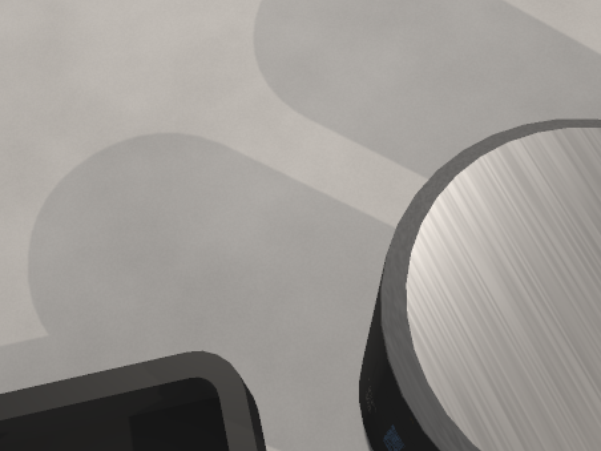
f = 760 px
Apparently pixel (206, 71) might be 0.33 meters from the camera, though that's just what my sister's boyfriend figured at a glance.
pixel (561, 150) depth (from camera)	0.14 meters
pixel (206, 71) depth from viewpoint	0.277 meters
